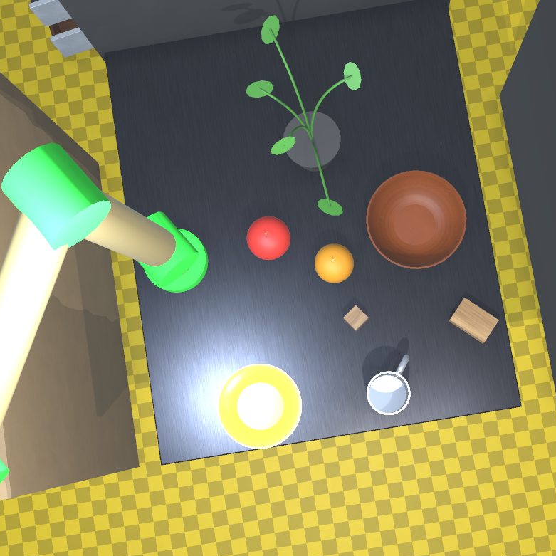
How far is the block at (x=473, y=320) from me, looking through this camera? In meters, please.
roughly 1.69 m

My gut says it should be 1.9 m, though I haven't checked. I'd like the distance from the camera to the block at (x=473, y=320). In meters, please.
roughly 1.69 m

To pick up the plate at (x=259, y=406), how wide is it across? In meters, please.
roughly 0.14 m

